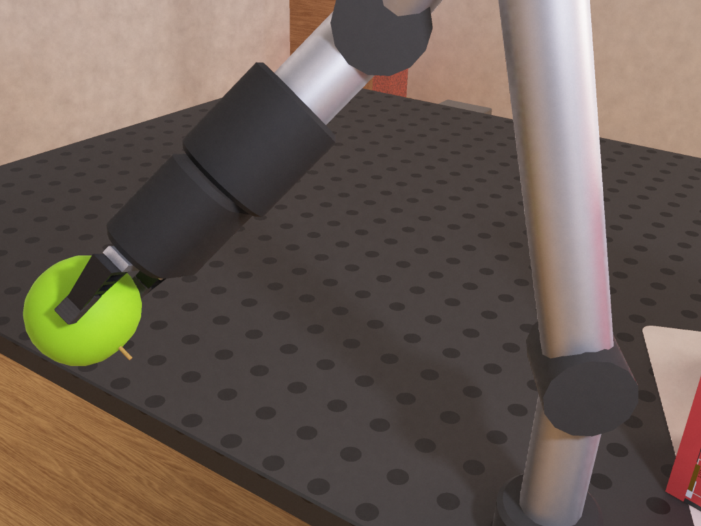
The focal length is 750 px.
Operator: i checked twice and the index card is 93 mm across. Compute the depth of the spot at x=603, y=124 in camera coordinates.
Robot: Roughly 3555 mm.
